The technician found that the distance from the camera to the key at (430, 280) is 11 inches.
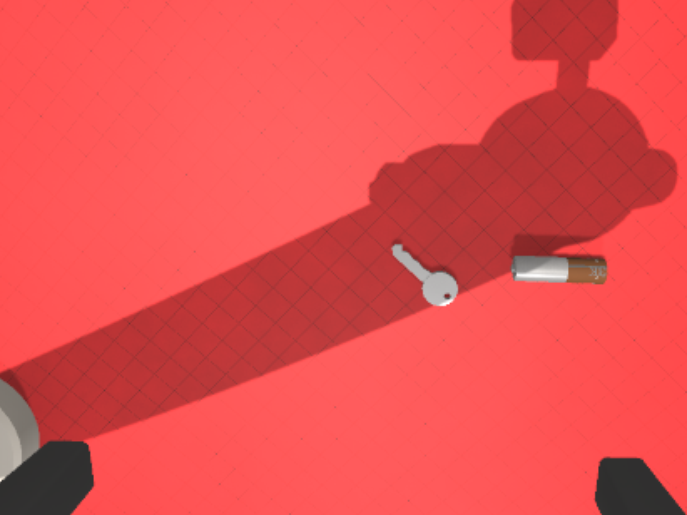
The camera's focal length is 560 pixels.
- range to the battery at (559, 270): 10.2 inches
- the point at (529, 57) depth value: 9.8 inches
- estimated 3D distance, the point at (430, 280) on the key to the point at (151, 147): 6 inches
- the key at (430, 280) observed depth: 11 inches
